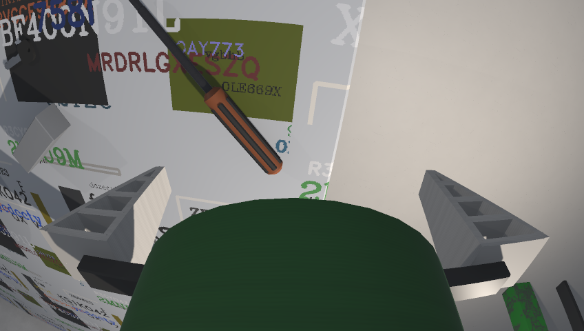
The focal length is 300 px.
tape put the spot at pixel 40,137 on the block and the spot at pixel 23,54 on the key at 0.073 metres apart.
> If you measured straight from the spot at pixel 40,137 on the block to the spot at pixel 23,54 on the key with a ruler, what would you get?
0.073 metres.
